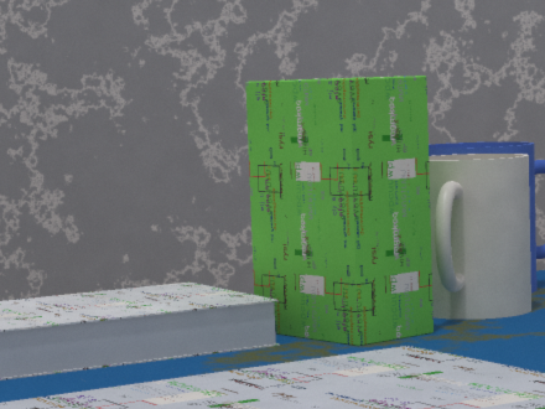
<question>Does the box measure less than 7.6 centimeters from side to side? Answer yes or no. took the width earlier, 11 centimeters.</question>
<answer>no</answer>
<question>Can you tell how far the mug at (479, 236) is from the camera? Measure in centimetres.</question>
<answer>107 centimeters</answer>
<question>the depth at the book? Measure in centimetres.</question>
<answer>94.3 centimeters</answer>
